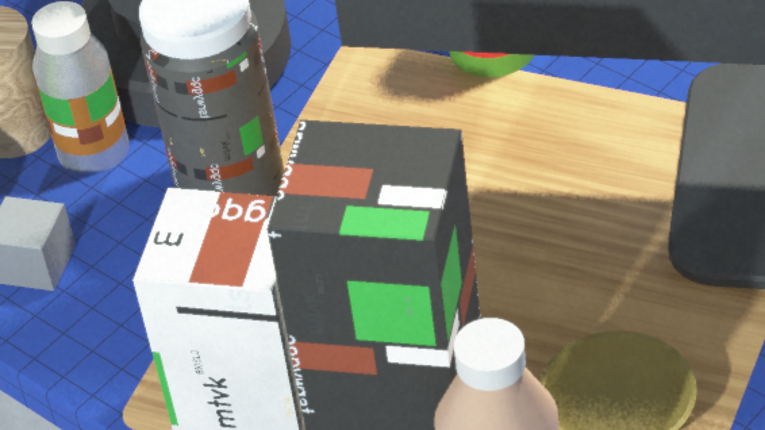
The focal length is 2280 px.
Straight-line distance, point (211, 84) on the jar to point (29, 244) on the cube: 0.135m.
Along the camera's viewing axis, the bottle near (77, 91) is 1.266m out.
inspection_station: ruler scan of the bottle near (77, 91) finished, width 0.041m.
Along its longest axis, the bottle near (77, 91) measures 0.102m.
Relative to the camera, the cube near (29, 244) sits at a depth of 1.219m.
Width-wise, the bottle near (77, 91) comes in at 0.041m.
